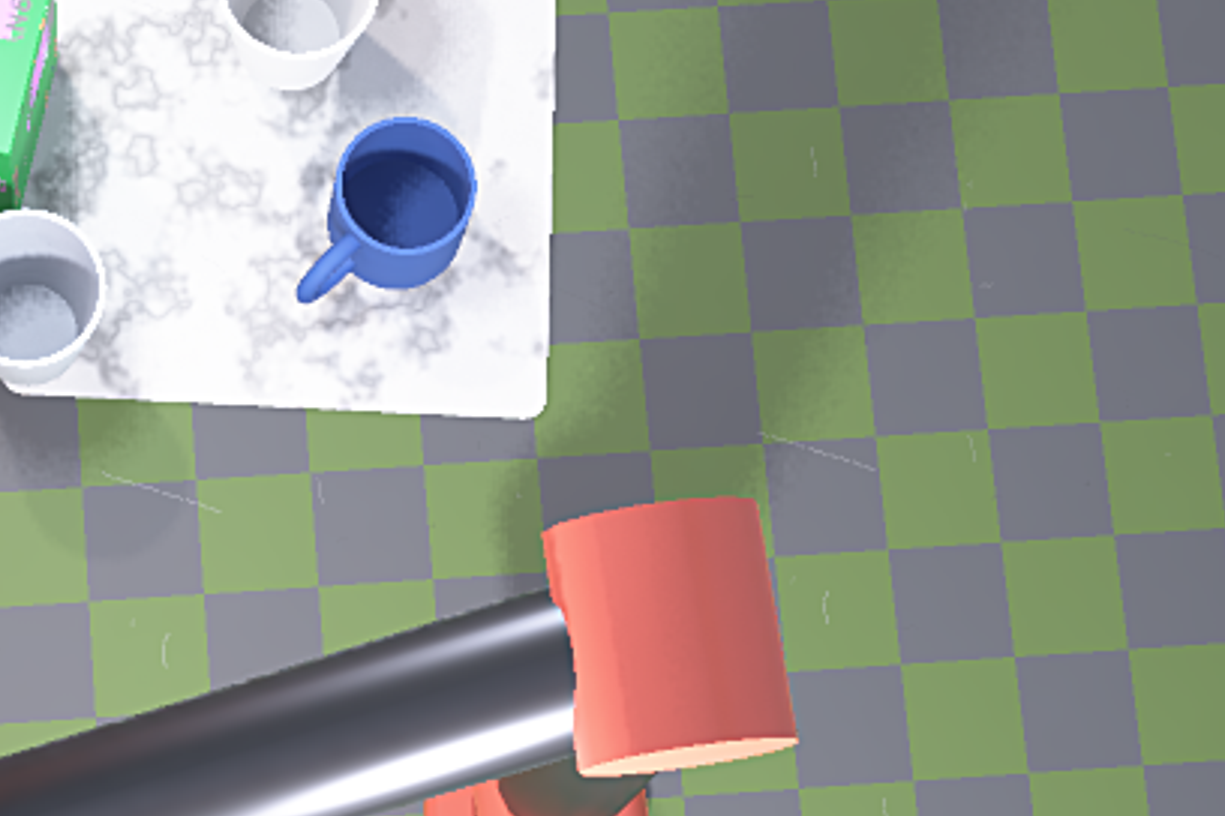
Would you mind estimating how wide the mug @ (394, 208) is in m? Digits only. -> 0.07
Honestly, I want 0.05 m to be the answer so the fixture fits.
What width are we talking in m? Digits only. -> 0.07
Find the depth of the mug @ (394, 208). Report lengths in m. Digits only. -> 2.31
